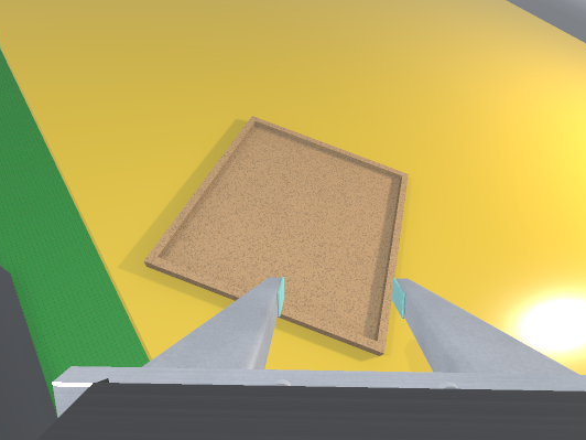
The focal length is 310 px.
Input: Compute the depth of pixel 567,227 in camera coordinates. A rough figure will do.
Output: 40 cm
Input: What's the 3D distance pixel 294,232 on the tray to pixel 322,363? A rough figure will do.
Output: 12 cm
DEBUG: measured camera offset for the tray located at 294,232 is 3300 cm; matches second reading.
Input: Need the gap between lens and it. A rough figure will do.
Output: It looks closer to 32 cm, so I'd double-check that 3300 cm.
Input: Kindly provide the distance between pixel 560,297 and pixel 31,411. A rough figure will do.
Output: 114 cm
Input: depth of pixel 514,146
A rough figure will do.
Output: 49 cm
